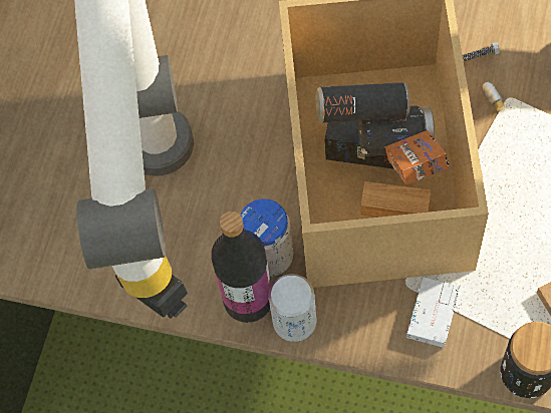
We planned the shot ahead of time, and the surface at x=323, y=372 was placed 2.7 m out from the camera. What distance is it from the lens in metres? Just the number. 2.7
